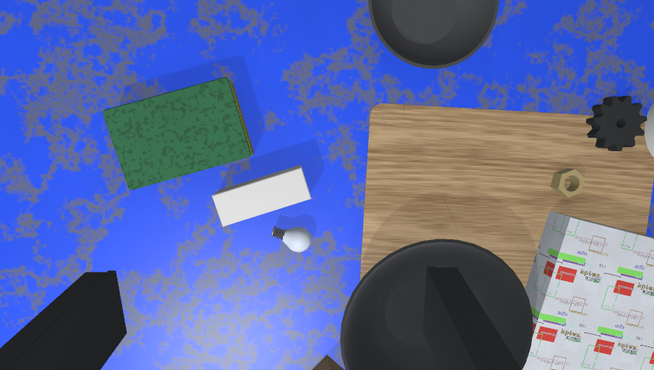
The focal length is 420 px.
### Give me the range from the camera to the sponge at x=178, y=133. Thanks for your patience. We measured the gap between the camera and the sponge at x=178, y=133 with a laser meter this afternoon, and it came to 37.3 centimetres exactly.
37.3 centimetres

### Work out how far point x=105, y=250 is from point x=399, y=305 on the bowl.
30 centimetres

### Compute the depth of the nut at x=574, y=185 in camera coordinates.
43.5 centimetres

